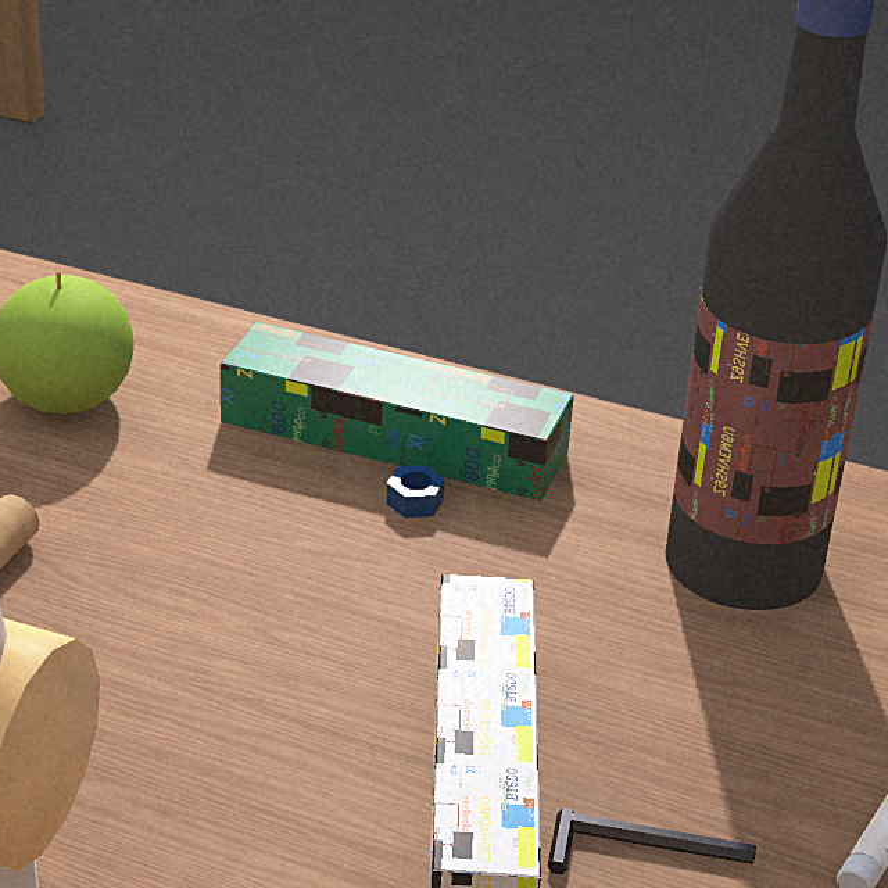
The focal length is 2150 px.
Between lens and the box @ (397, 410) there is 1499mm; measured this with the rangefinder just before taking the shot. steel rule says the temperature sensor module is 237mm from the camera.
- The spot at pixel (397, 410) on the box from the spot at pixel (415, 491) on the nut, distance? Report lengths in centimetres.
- 6.4 centimetres.
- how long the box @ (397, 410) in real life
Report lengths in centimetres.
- 25.4 centimetres.
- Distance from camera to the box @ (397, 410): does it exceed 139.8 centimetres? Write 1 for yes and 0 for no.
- 1
